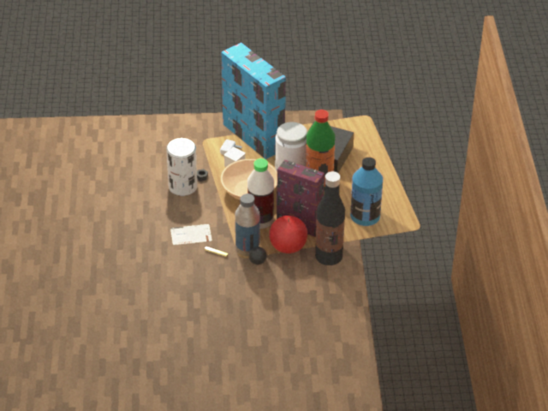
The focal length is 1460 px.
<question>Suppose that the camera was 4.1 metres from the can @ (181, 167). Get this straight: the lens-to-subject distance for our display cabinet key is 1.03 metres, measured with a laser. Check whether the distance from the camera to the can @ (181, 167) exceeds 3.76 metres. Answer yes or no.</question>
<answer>yes</answer>
